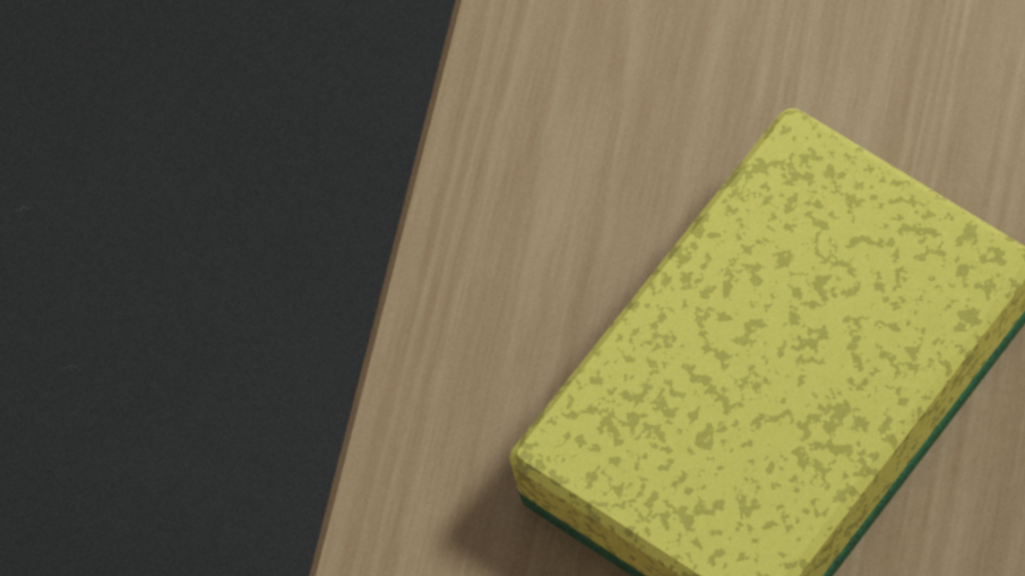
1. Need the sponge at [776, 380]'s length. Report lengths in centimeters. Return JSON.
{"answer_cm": 11.2}
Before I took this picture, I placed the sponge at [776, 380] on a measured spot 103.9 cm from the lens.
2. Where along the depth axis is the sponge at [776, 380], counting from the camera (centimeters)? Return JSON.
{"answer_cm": 103.9}
